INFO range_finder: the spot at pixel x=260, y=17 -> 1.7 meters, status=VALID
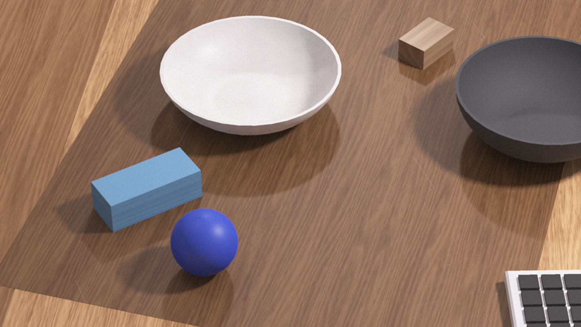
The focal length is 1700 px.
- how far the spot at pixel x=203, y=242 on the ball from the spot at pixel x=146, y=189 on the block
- 0.11 meters
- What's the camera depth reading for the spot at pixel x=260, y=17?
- 1.7 meters
